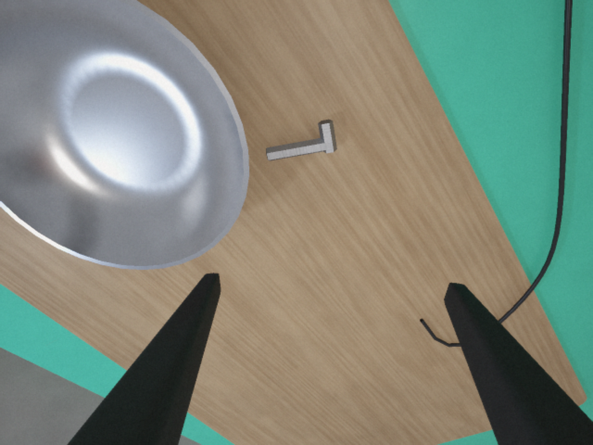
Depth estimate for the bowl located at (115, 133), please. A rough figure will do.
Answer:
About 22 centimeters
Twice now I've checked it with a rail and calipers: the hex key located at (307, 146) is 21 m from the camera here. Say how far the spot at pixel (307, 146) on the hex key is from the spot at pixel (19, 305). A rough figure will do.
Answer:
About 29 centimeters
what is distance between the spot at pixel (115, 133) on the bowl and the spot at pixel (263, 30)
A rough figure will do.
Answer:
About 11 centimeters
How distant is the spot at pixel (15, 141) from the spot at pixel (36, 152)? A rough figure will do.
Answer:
About 1 centimeter
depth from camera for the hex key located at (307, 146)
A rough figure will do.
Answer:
That 21 m doesn't fit this picture. I'd estimate 21 centimeters.
